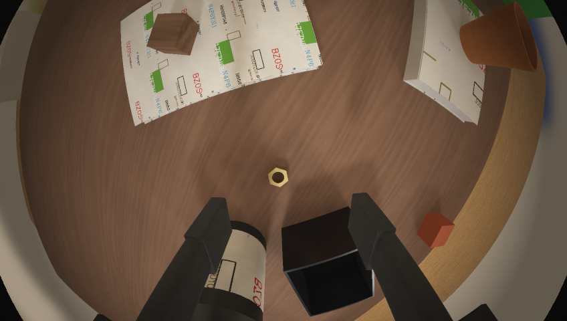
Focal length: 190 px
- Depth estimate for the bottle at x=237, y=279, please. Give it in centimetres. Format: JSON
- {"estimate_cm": 11.5}
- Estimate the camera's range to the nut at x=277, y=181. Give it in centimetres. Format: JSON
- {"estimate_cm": 16.8}
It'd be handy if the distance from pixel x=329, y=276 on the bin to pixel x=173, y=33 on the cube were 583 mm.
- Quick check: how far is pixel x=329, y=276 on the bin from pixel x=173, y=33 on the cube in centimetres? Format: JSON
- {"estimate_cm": 28.6}
